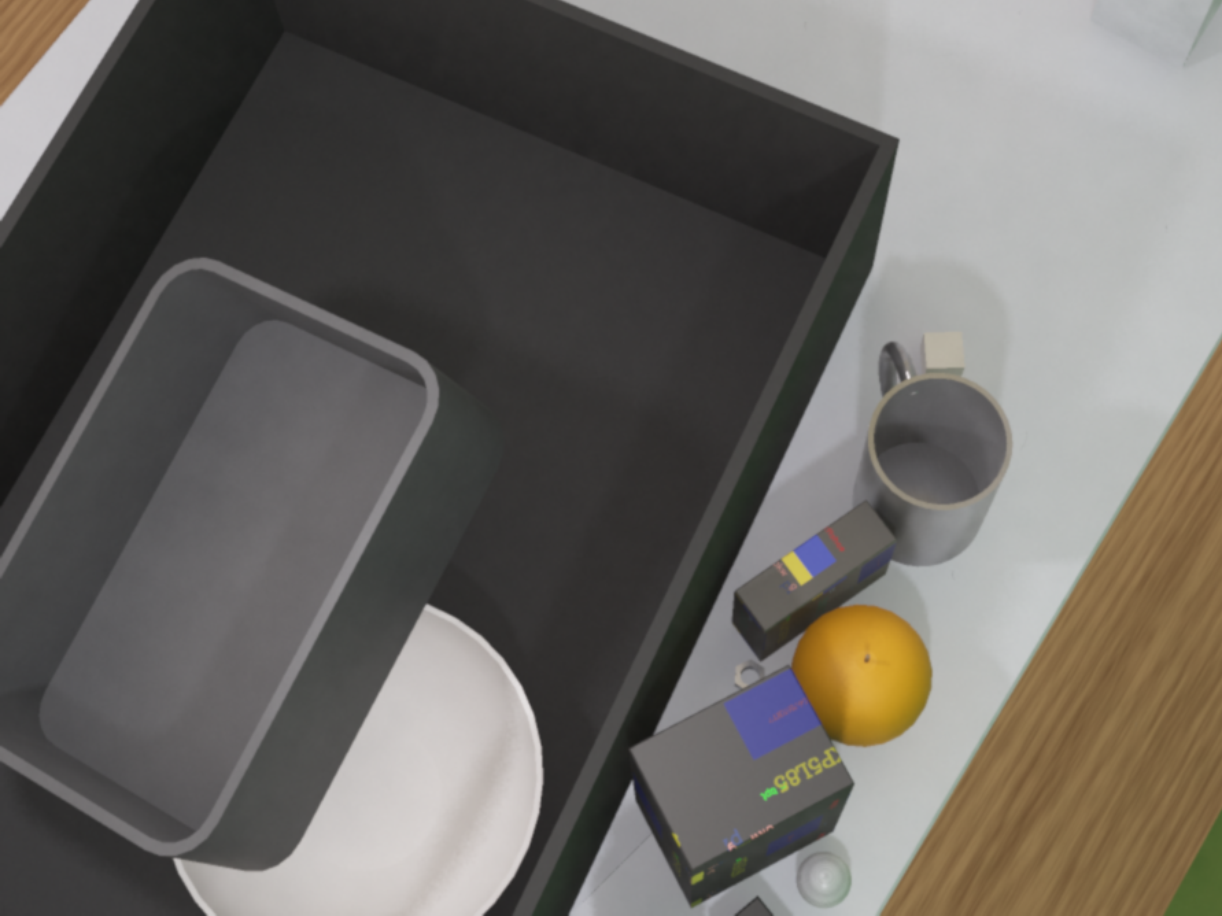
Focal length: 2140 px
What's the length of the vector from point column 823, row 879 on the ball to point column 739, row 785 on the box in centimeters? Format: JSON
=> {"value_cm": 14.1}
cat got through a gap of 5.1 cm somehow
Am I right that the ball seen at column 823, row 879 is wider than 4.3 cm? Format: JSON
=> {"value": false}
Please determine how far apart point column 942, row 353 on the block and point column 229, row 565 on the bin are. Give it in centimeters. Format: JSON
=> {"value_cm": 41.7}
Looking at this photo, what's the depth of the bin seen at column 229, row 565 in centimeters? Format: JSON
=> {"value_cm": 112.5}
